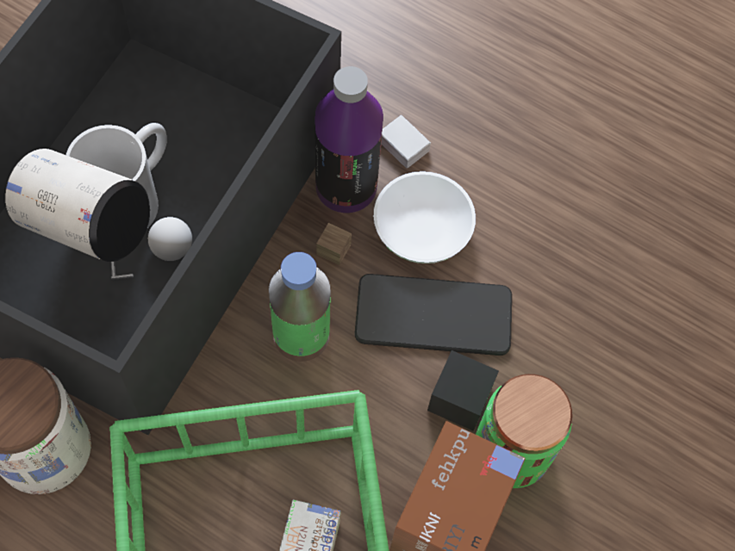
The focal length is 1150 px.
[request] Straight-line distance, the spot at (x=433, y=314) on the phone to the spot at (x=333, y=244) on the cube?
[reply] ~12 centimetres
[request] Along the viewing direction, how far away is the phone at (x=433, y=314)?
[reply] ~112.3 centimetres
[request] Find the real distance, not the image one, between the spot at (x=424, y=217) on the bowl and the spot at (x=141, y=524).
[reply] ~41 centimetres
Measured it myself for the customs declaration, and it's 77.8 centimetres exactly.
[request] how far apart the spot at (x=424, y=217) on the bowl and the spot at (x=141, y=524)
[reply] 77.8 centimetres
